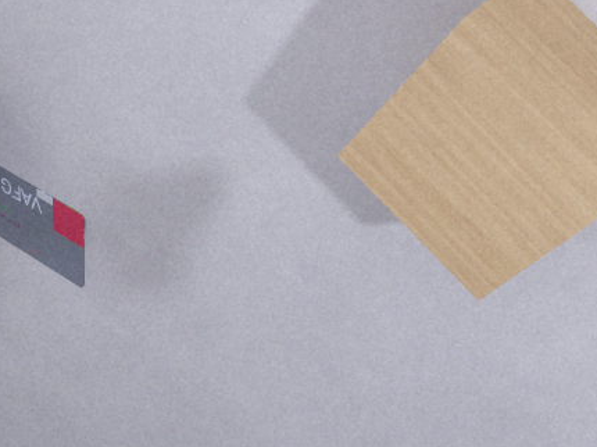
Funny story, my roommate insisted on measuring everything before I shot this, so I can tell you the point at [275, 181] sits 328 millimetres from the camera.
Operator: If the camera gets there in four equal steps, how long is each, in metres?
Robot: 0.082 meters
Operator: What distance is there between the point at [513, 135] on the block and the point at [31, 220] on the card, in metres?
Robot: about 0.322 meters
